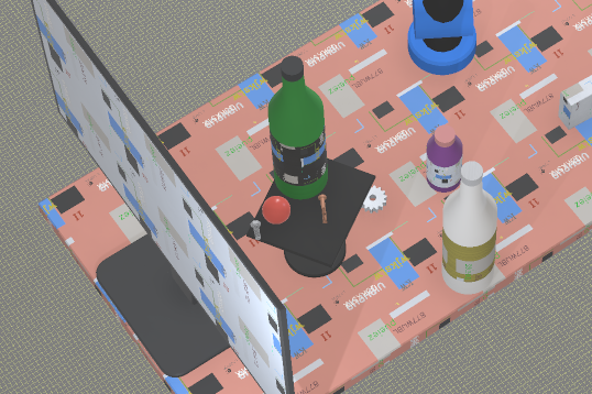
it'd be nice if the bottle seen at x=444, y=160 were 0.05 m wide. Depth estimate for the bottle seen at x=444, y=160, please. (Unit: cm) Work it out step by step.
Real size ≈ 5.1 cm
Edges: (426, 157), (461, 159)
Size in pixels = √((461 − 426)² + (159 − 157)²) = 35 px
Focal length ≈ 2480 px
Distance = focal length × real size / size in pixels = 2480 × 5.1 / 35 = 361.4 cm
